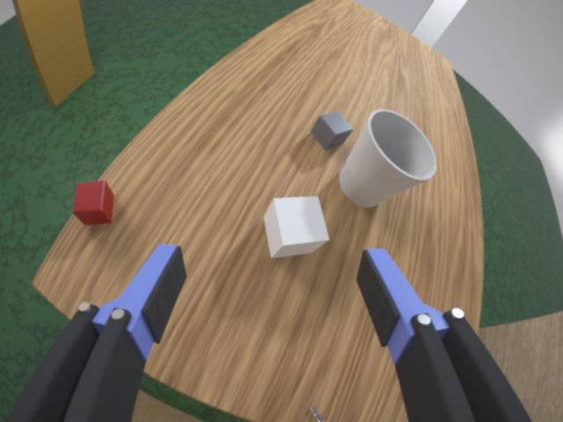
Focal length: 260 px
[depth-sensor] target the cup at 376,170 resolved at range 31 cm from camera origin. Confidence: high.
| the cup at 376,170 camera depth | 31 cm |
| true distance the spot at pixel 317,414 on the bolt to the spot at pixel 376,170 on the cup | 31 cm |
